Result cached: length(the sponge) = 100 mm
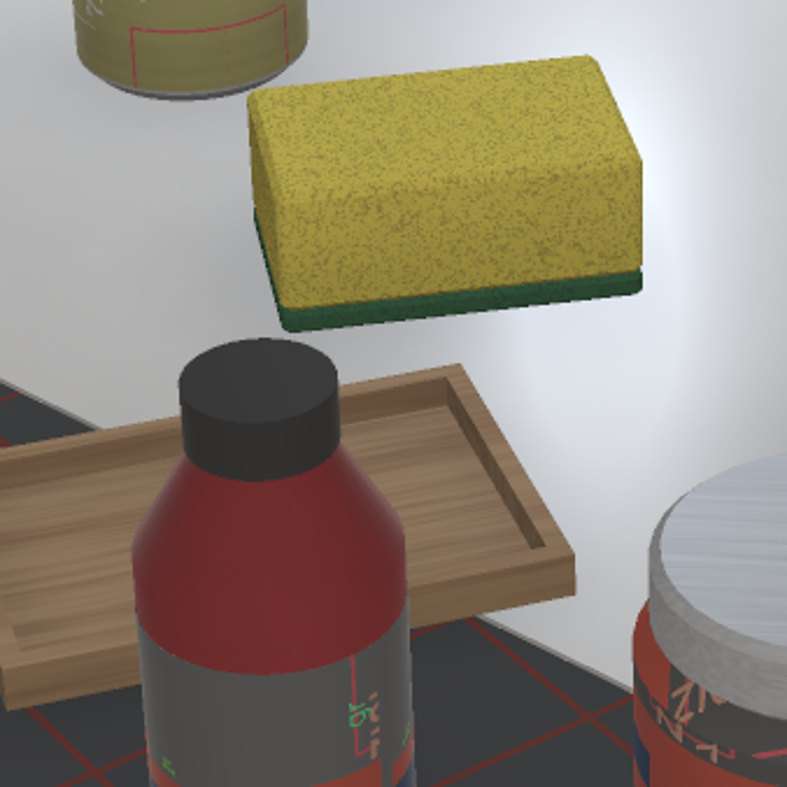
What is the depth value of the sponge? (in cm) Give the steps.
Actual size = 10.0 cm (your figure)
Endpoints: (256, 213), (640, 172)
Size in the image = √((640 − 256)² + (213 − 172)²) = 386 px
Focal length ≈ 3880 px
Distance = focal length × actual size / size in the image = 3880 × 10.0 / 386 = 100.5 cm
